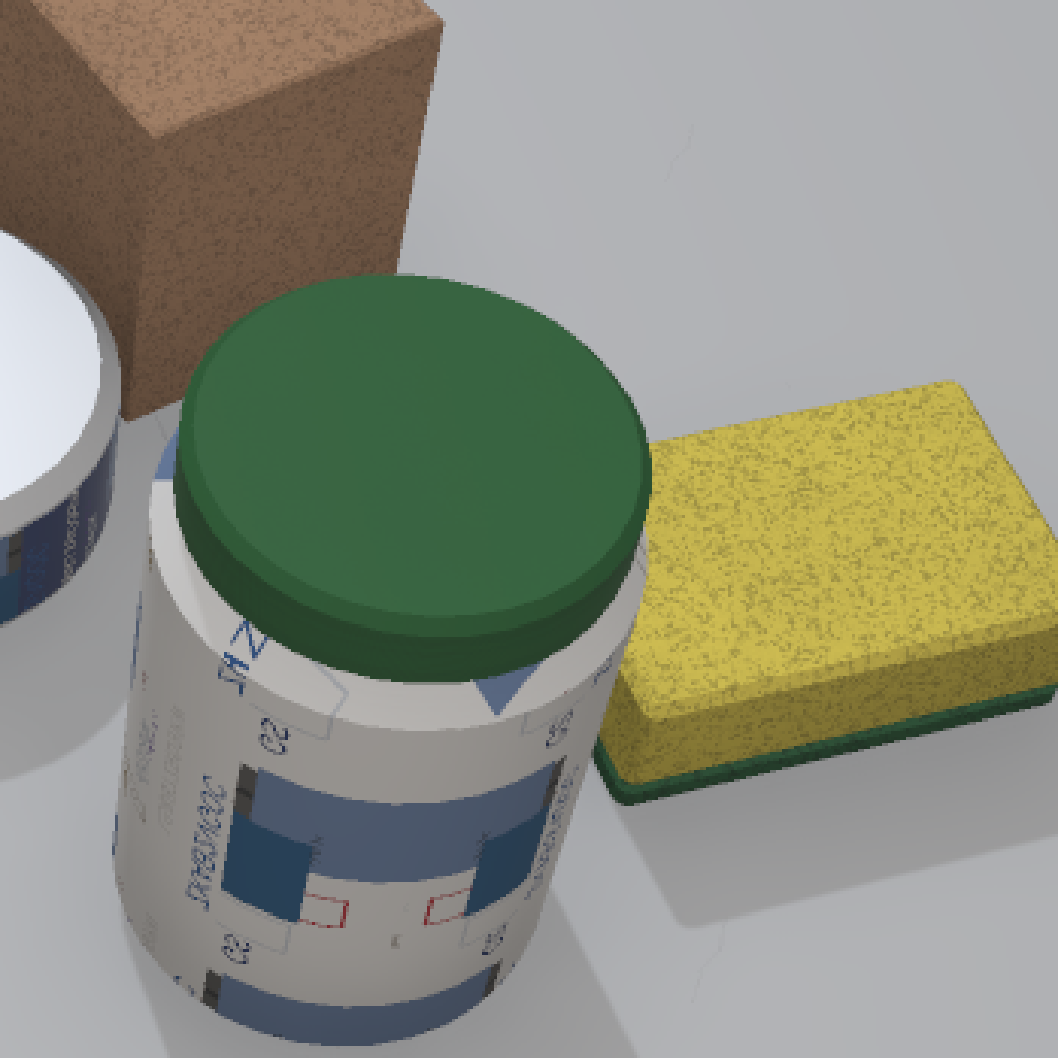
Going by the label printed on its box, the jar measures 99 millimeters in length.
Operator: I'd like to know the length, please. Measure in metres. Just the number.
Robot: 0.099
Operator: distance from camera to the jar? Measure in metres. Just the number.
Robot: 0.331
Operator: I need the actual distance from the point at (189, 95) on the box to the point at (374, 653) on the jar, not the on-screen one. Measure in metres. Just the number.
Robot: 0.118
